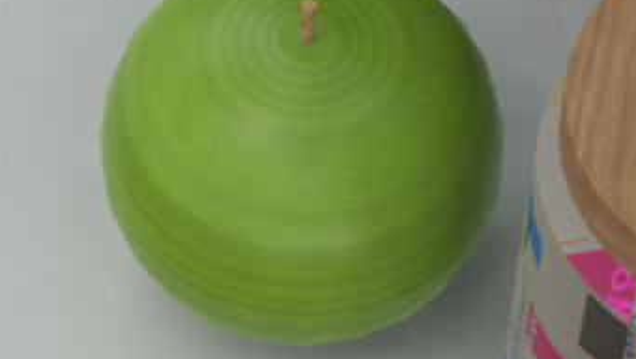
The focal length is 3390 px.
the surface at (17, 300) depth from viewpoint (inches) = 25
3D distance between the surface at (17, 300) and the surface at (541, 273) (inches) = 5
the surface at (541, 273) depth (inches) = 21
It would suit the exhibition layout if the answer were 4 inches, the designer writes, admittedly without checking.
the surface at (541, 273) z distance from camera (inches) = 21
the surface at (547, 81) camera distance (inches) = 26
